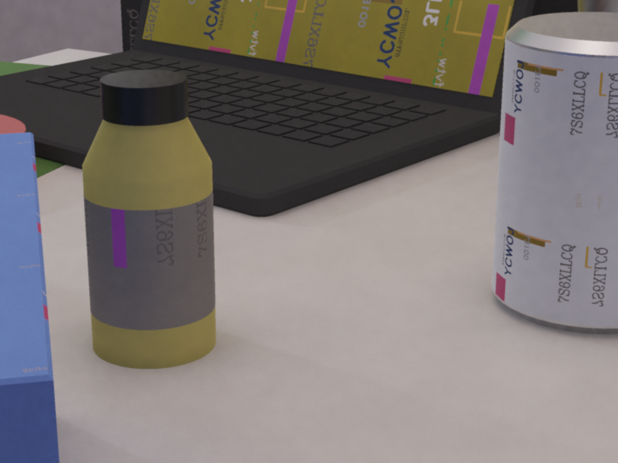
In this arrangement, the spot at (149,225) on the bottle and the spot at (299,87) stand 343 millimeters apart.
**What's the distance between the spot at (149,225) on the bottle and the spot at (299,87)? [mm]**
343 millimeters

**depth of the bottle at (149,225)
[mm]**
357 millimeters

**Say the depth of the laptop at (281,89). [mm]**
686 millimeters

